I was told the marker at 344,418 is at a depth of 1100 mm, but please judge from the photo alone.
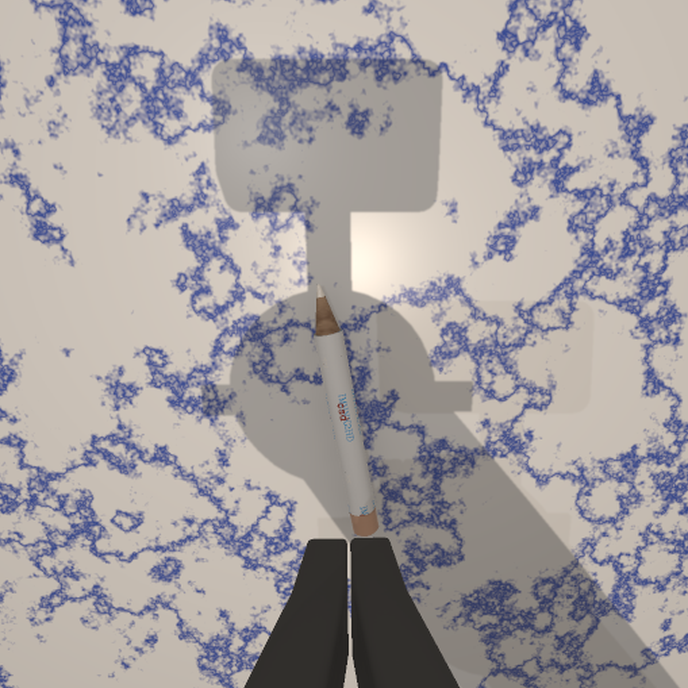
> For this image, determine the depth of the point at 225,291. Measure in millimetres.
The point at 225,291 sits about 203 mm away.
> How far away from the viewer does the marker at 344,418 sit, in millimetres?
204 mm.
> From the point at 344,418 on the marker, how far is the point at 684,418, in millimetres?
My estimate is 164 mm.
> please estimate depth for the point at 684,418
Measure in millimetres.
About 218 mm from the camera.
